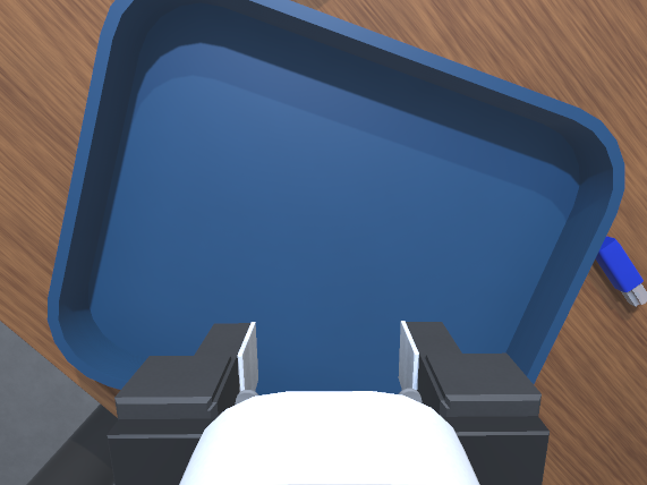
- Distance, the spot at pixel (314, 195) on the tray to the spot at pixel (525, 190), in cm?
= 14.2
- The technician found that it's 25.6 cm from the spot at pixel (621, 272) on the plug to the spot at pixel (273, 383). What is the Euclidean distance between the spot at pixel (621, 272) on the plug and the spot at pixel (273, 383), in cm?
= 25.6
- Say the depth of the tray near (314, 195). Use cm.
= 27.2
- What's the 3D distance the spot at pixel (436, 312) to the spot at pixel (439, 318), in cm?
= 0.6
